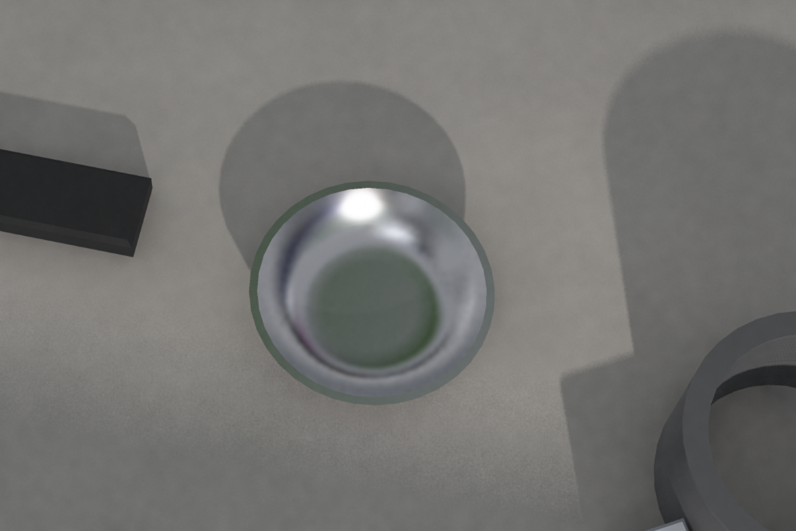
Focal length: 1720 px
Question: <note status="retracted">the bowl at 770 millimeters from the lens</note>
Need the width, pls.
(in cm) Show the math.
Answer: Depth ≈ 62.2 cm
Edges: (250, 284), (494, 301)
Apparent size = √((494 - 250)² + (301 - 284)²) = 245 px
Actual size = depth · apparent size / focal length = 62.2 · 245 / 1720 = 8.9 cm
